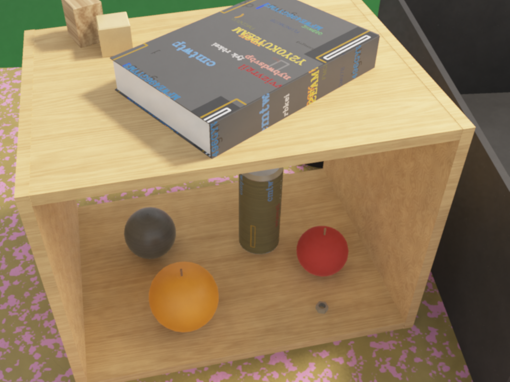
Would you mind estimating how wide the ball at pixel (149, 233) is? About 0.065 m
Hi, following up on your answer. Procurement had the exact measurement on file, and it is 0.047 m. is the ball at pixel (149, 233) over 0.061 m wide No
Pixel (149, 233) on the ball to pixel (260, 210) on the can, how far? About 0.101 m
